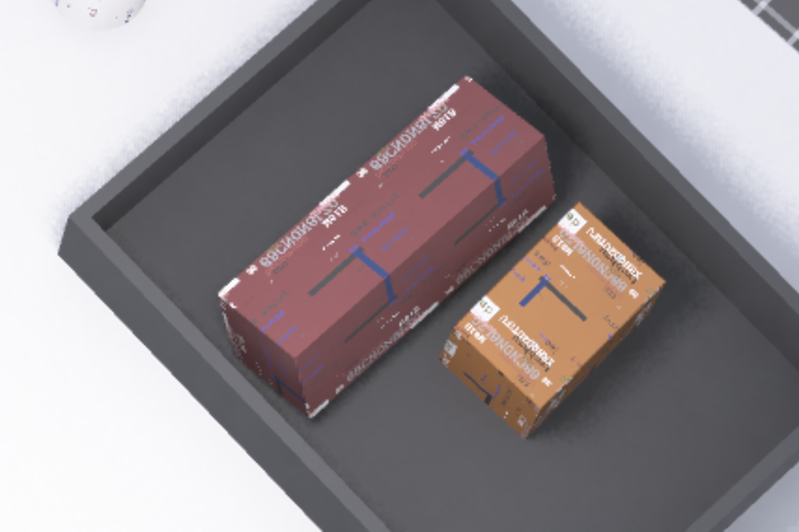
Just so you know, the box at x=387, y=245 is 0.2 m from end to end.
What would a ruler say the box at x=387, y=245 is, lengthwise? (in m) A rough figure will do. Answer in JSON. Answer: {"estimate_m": 0.2}
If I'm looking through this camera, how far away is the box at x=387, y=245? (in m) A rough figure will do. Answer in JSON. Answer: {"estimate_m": 3.8}
